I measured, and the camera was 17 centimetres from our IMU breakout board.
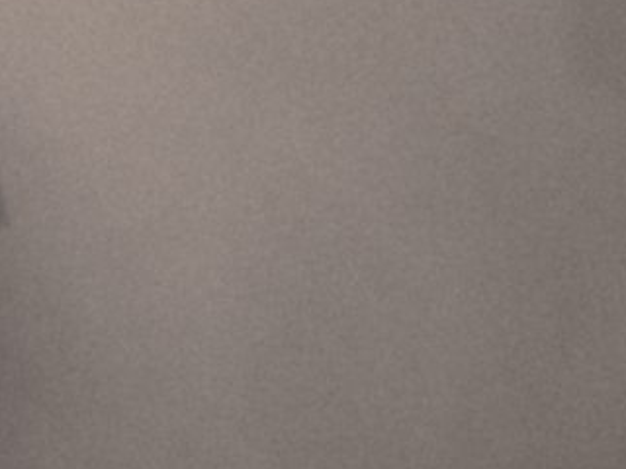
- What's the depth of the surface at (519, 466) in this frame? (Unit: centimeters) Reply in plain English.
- That's 12.6 centimetres.
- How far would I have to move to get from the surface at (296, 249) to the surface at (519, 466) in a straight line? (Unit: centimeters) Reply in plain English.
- Roughly 4.2 centimetres.
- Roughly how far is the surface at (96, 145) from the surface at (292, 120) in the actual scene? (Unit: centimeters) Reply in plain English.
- The distance is about 2.3 centimetres.
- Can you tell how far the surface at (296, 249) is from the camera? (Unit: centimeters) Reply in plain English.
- I'd estimate 11.7 centimetres.
